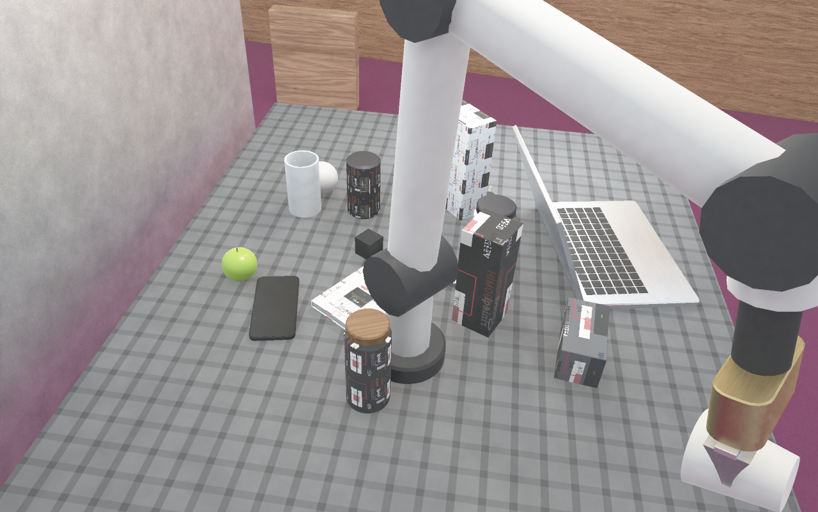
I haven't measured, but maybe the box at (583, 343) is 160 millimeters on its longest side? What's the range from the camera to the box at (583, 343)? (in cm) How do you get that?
True span ≈ 13.1 cm
Edges: (578, 383), (589, 302)
Apparent span = √((589 - 578)² + (383 - 302)²) = 82 px
Focal length ≈ 640 px
Depth = focal length · true span / apparent span = 640 · 13.1 / 82 = 102.2 cm
